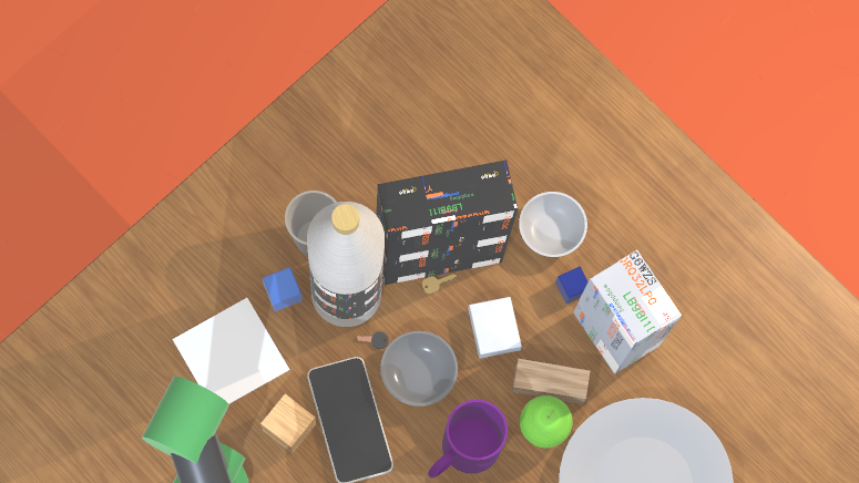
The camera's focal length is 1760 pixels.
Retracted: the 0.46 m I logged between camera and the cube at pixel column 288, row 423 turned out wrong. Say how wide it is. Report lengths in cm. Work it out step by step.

Depth ≈ 212.4 cm
Edge pixels: (271, 410), (305, 436)
Size in pixels = √((305 − 271)² + (436 − 410)²) = 43 px
Physical size = depth × size in pixels ÷ focal length = 212.4 × 43 ÷ 1760 = 5.2 cm
